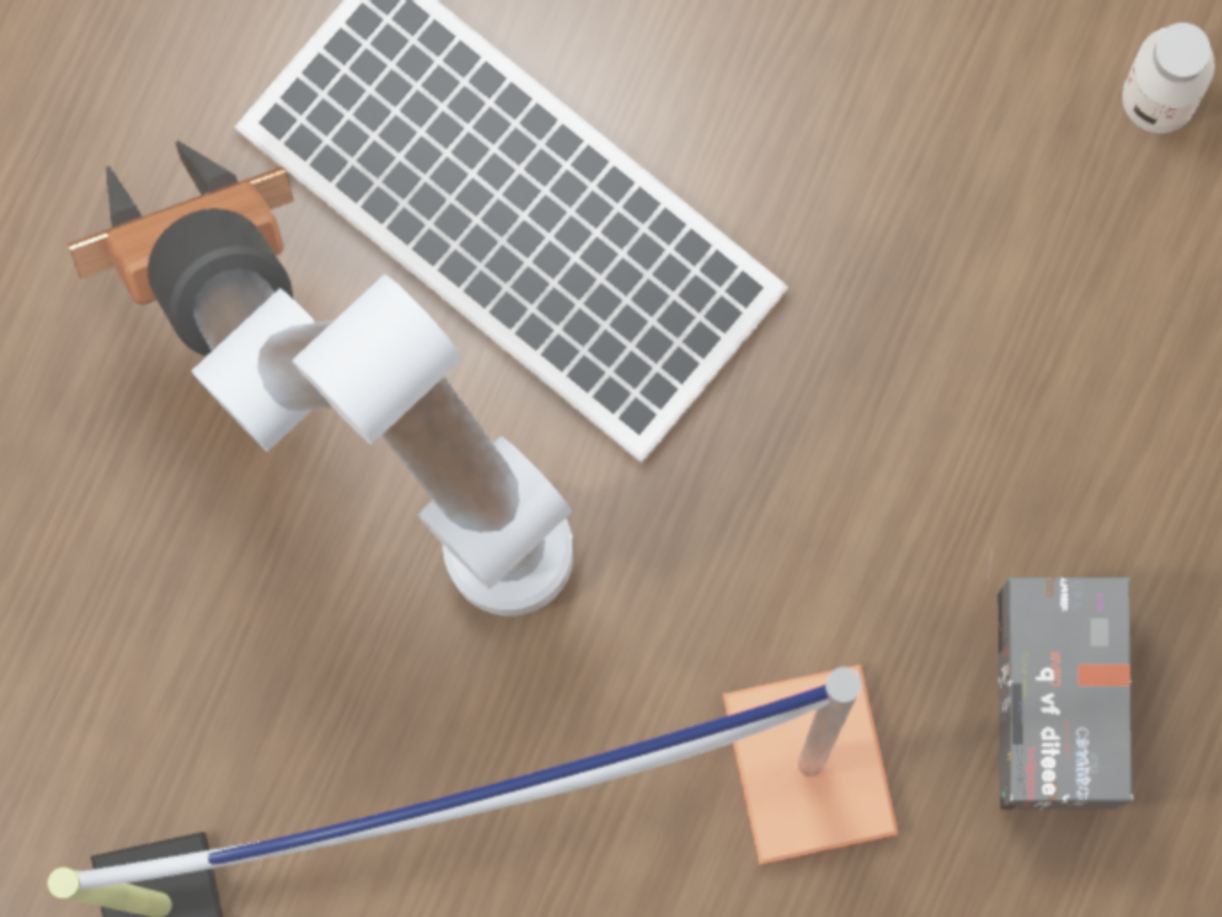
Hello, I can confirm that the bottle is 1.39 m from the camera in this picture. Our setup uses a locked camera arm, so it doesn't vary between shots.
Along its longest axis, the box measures 0.09 m.
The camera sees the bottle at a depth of 1.39 m.
